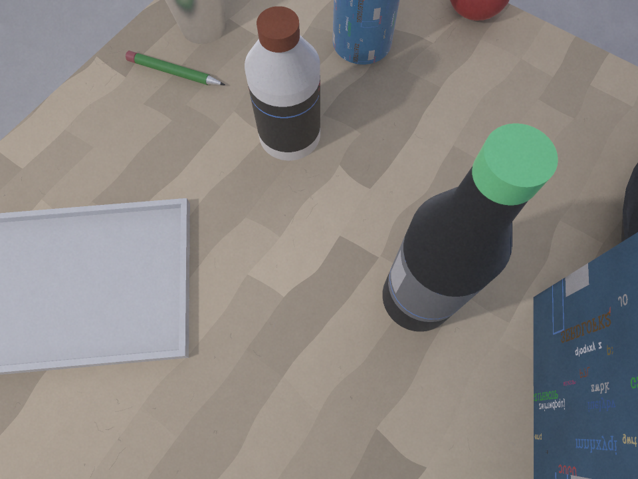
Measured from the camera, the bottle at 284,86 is 37 centimetres away.
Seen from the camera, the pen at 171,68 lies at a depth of 49.2 centimetres.
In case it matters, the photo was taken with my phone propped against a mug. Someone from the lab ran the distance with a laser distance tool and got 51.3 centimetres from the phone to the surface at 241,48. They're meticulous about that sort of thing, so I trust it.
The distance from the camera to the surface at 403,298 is 34.8 centimetres.
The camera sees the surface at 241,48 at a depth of 51.3 centimetres.
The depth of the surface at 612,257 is 30.1 centimetres.
